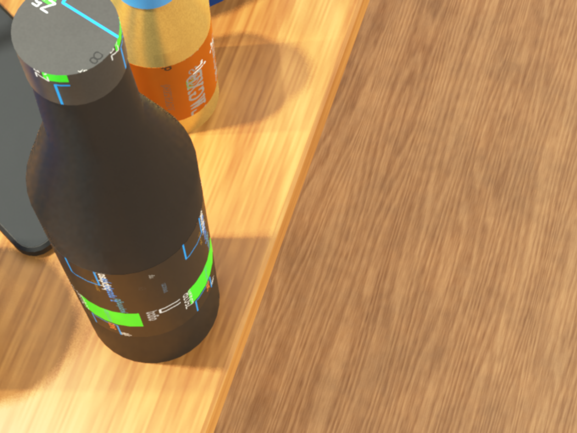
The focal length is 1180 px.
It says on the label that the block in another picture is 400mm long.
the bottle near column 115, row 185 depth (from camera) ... 379mm
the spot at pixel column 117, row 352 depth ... 526mm
